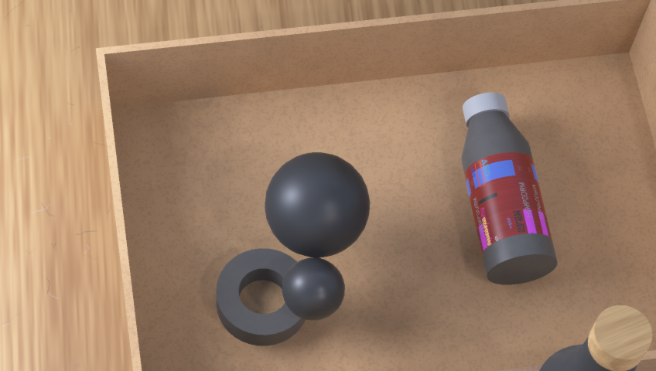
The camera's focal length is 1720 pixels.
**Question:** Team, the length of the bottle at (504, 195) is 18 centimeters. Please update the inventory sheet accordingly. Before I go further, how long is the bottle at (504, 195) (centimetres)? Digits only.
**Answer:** 18

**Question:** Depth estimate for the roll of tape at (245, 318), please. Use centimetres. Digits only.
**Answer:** 150

